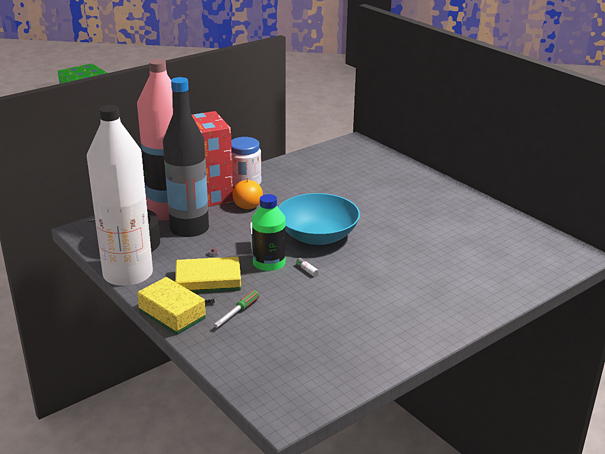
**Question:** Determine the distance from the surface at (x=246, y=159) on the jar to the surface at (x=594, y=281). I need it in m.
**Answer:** 0.72

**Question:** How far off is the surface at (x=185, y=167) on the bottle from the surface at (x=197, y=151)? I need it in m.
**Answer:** 0.04

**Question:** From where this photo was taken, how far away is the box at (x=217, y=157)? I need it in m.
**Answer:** 1.62

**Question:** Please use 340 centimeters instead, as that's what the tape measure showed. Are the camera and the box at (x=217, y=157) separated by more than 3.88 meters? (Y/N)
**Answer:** N

